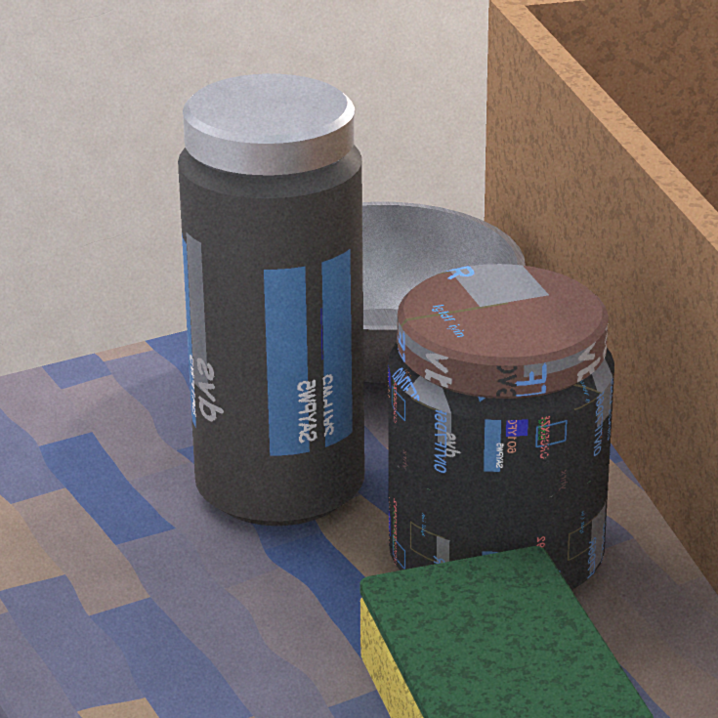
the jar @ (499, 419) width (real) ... 73 mm.
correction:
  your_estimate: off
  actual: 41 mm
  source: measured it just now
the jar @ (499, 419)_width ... 41 mm.
